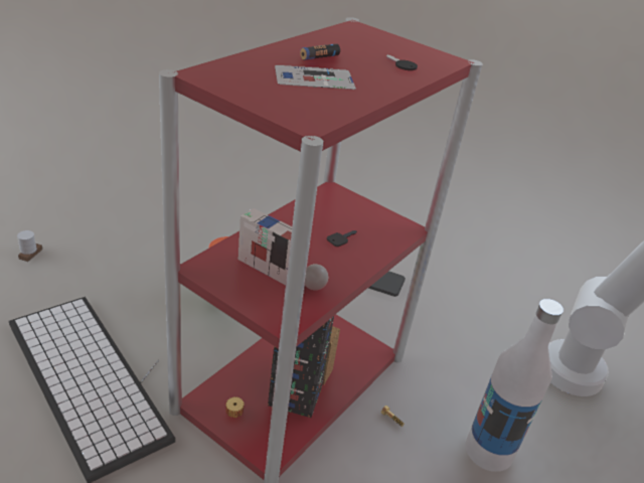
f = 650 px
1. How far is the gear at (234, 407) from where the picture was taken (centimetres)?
97.8
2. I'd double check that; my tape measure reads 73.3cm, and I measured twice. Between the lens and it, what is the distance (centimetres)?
73.3
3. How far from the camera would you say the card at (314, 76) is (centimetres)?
54.1
